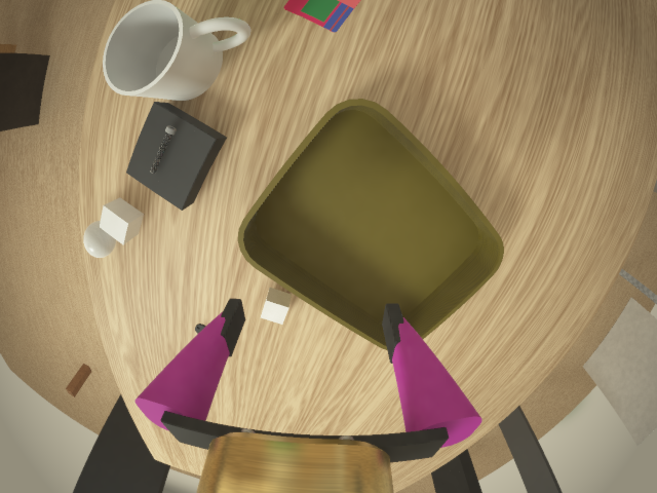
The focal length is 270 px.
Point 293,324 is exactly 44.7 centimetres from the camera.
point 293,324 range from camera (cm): 44.7
